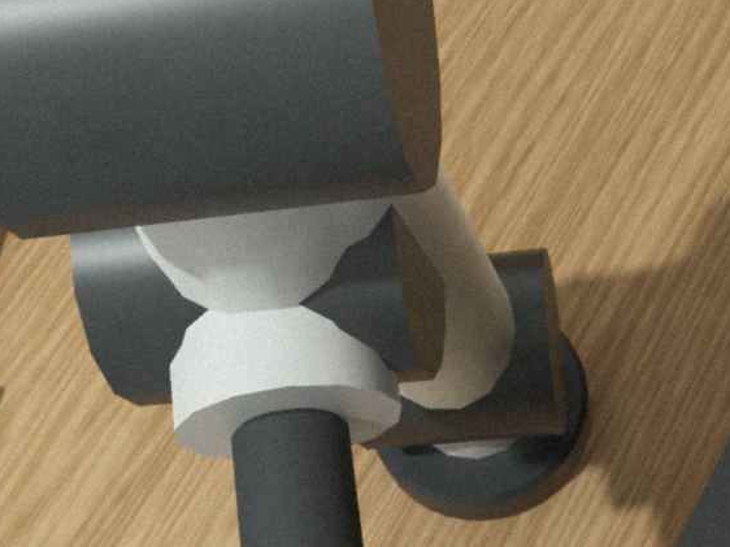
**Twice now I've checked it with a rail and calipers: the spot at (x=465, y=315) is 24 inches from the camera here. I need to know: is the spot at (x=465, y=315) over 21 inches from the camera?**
Yes.

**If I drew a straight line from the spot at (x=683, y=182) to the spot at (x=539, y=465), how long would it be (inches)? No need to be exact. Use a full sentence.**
As the crow flies, the spot at (x=683, y=182) to the spot at (x=539, y=465) is 9 inches.

